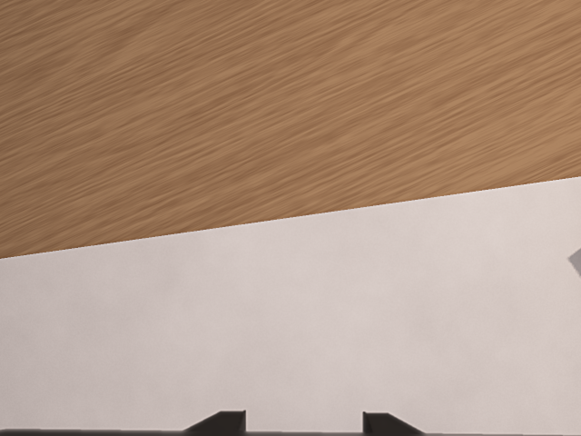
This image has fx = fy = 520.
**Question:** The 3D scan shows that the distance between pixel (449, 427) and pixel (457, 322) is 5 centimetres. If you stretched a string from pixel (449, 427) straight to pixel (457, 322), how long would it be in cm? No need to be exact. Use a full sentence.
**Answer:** Measured in 3D, the distance from pixel (449, 427) to pixel (457, 322) is 5 centimetres.

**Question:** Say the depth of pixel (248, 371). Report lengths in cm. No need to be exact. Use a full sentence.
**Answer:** The camera sees pixel (248, 371) at a depth of 25 centimetres.

